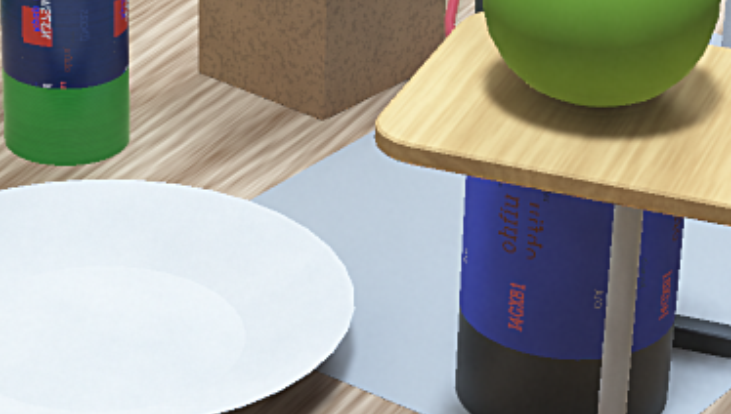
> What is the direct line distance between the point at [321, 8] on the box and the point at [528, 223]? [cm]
30.3 cm
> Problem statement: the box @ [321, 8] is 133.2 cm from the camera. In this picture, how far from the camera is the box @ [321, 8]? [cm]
133.2 cm
